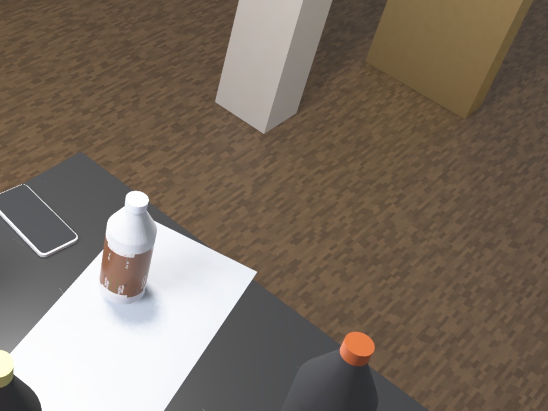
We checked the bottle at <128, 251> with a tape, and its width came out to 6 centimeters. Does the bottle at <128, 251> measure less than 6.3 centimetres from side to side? Yes
